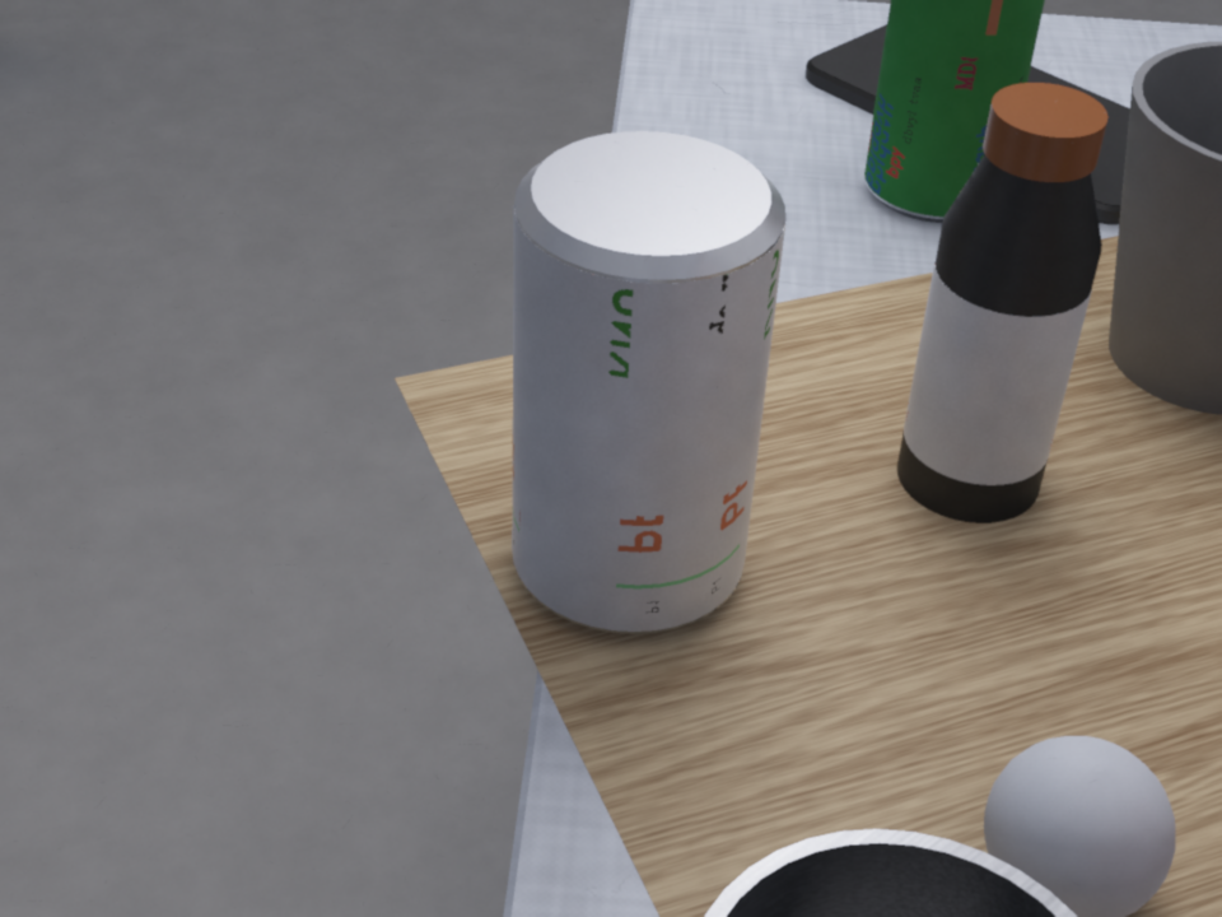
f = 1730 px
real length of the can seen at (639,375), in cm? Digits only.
13.2
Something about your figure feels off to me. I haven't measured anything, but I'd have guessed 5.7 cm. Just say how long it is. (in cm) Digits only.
13.2
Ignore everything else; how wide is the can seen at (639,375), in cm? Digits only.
6.4
